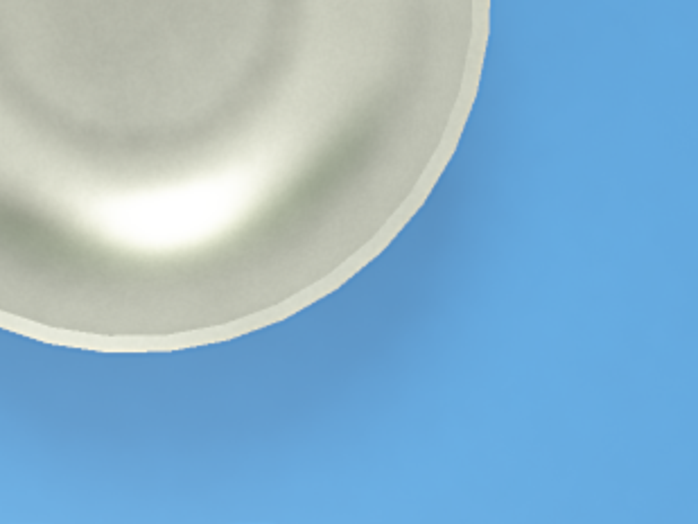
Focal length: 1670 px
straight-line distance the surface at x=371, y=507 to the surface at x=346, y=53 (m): 0.092
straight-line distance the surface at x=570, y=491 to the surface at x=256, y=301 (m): 0.085
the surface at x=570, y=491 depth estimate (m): 0.342
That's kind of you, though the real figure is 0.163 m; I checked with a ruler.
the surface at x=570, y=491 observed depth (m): 0.163
